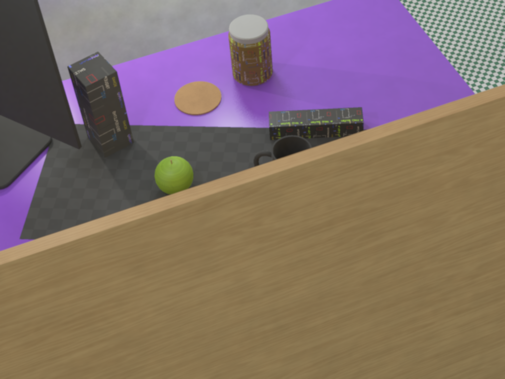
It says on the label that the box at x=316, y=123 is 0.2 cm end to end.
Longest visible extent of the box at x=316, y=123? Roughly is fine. About 0.2 meters, going by the photo. Is 0.2 cm a typo?
